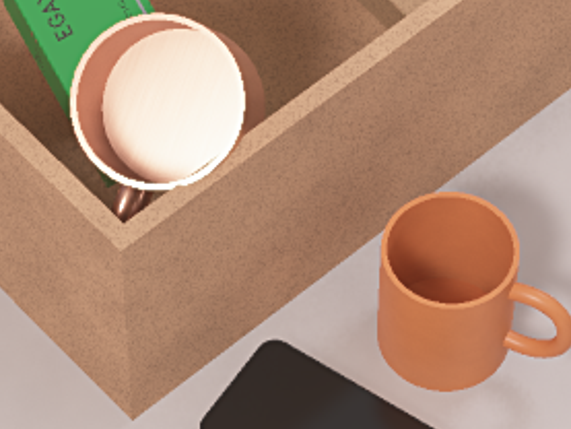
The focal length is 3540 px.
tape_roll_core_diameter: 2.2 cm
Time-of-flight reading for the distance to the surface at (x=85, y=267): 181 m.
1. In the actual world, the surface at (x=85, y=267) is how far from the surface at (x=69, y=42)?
approx. 14 cm
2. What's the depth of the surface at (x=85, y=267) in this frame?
About 181 cm, going by the photo. Is 181 m a typo?
